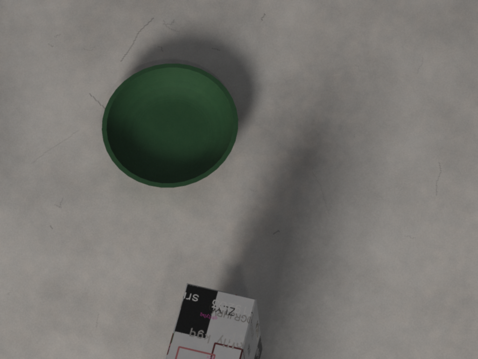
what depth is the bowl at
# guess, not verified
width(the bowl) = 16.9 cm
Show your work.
Actual size ≈ 8.5 cm
Opposite edges: (102, 125), (237, 125)
Apparent size = 237 − 102 = 135 px
Focal length ≈ 1690 px
Depth = focal length × actual size ÷ apparent size = 1690 × 8.5 ÷ 135 = 106.4 cm
